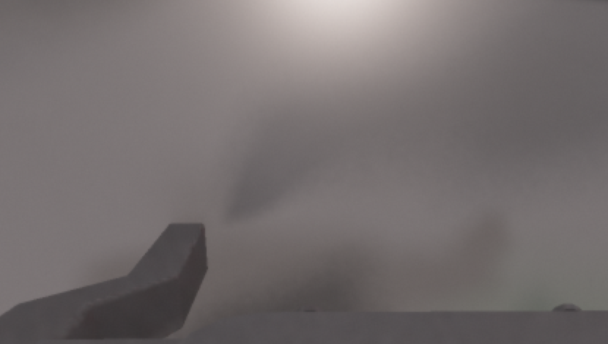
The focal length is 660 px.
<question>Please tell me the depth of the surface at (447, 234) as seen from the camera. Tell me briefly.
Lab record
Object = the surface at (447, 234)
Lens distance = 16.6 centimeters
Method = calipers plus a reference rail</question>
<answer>In camera coordinates, the surface at (447, 234) has a depth of 16.6 centimeters.</answer>
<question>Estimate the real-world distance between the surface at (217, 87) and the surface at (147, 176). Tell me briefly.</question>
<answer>Taking depth into account, the surface at (217, 87) and the surface at (147, 176) are 2.6 centimeters apart.</answer>
